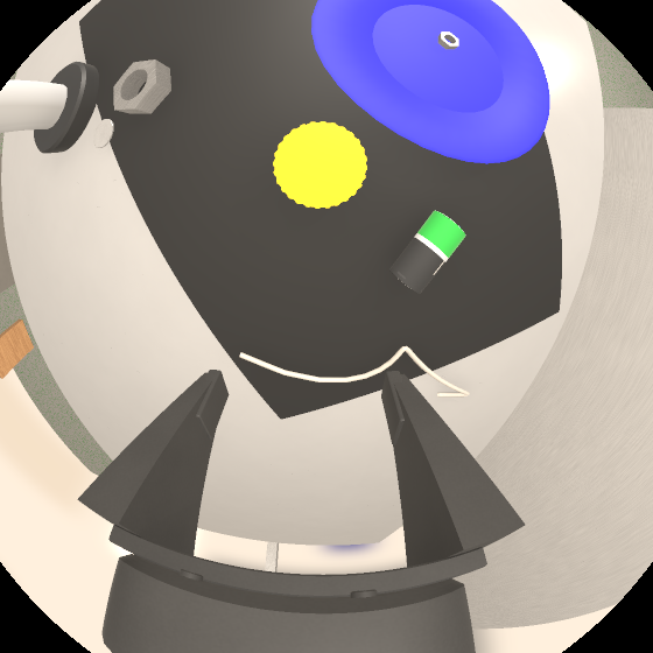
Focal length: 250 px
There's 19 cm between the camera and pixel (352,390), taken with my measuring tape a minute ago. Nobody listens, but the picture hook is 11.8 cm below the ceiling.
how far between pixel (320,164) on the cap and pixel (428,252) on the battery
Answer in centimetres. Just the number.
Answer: 6.7
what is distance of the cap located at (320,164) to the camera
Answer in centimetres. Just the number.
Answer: 9.3
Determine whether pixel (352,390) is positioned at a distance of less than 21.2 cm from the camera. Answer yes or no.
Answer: Yes.
